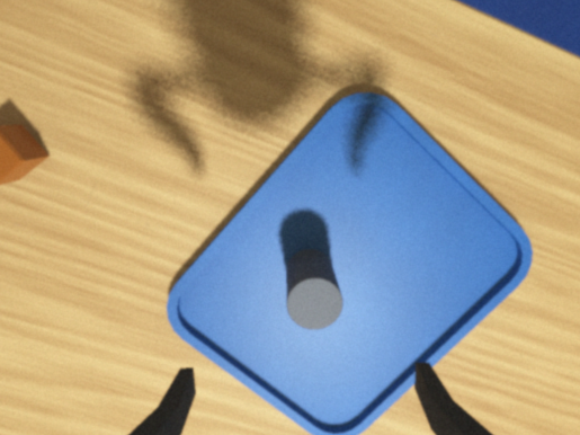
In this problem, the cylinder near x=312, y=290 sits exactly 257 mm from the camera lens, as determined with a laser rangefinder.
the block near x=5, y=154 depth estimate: 265 mm.
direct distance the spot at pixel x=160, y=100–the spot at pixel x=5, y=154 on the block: 96 mm.
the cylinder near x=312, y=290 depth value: 257 mm.
